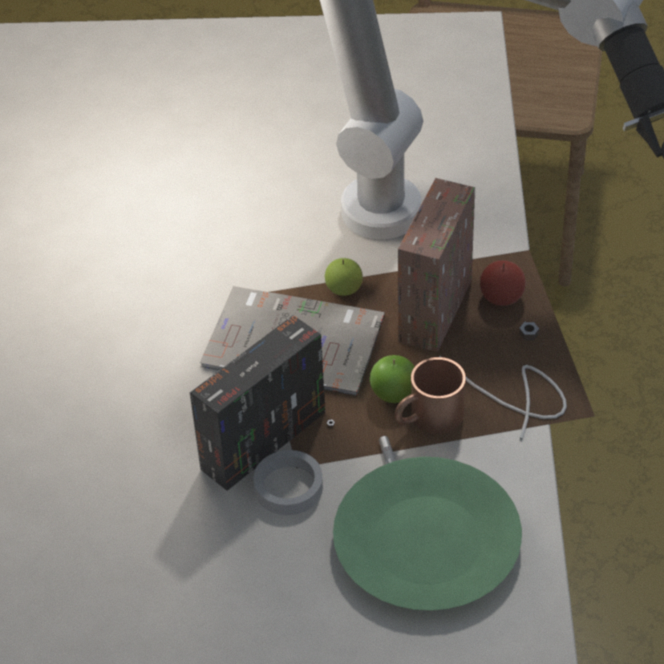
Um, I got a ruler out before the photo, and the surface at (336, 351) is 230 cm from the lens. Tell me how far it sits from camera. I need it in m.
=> 2.3
